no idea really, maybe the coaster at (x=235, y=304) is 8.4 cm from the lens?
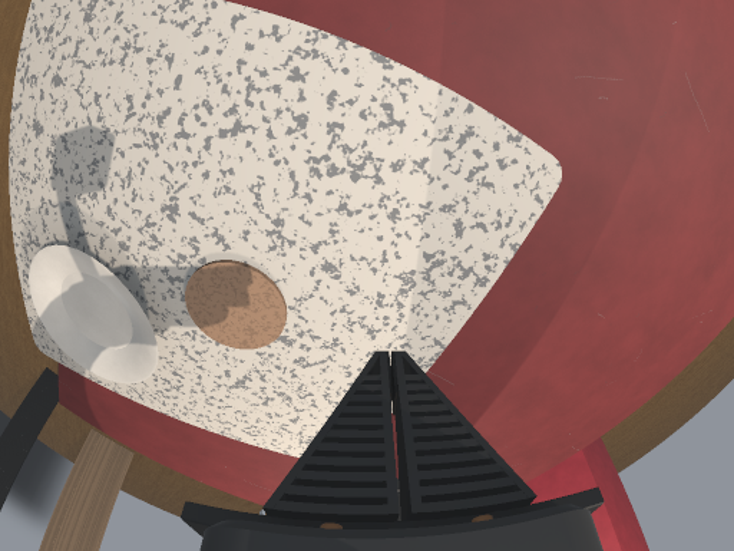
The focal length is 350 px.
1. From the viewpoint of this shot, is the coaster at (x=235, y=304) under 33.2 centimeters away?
yes
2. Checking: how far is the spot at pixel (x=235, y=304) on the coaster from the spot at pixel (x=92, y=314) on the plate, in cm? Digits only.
16.6
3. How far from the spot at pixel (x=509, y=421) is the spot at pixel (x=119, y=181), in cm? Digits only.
45.5
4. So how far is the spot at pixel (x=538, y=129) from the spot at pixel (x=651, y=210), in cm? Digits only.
14.1
